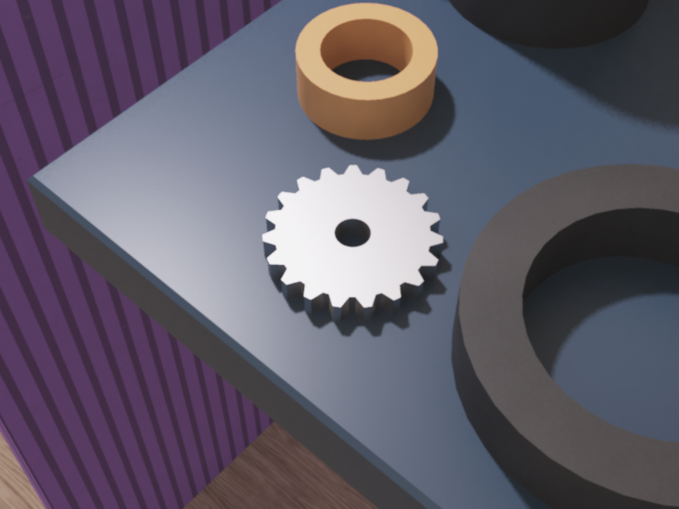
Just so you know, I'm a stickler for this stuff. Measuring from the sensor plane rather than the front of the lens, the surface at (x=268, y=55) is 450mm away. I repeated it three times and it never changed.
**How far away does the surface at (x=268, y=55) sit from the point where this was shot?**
450mm

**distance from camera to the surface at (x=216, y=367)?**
388mm

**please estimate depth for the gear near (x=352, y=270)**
368mm

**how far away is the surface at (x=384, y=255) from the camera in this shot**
371mm

